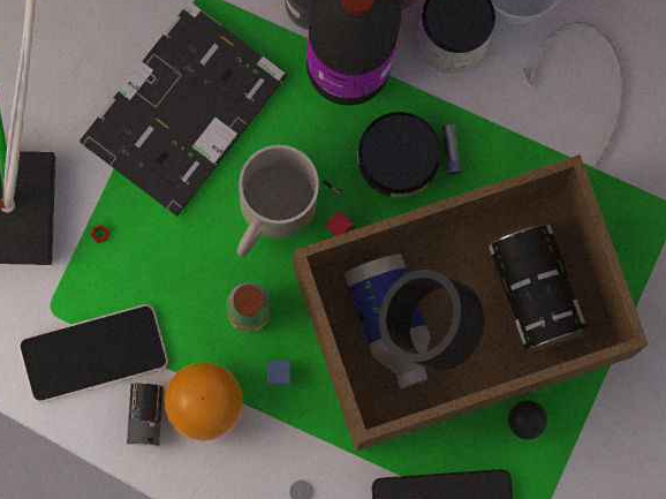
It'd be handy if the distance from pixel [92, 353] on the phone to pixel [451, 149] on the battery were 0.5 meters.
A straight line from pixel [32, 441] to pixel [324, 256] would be 1.1 meters long.
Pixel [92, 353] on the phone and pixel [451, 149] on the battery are 0.4 meters apart.
